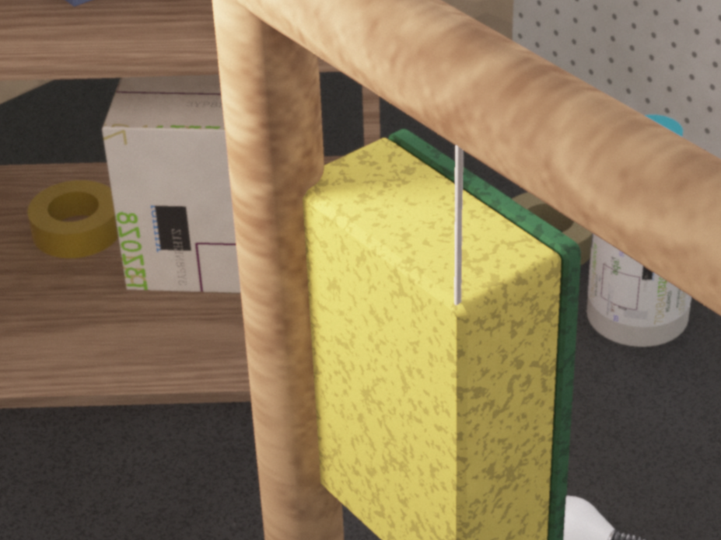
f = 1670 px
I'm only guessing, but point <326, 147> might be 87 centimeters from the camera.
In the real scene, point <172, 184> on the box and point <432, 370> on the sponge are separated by 55 centimeters, point to point.
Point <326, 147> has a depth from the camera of 114 centimeters.
